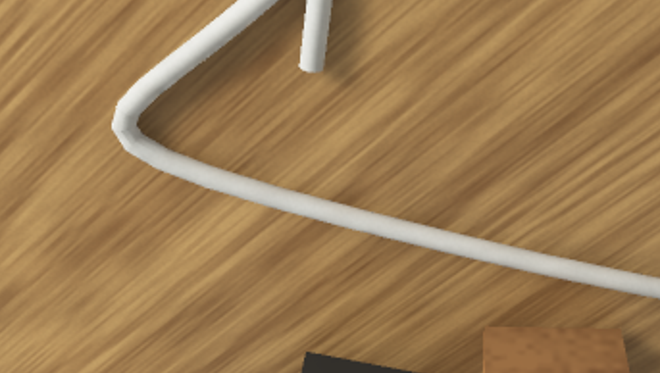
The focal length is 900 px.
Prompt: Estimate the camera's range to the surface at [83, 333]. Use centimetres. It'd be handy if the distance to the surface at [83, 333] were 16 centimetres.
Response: It's about 20.7 centimetres away.

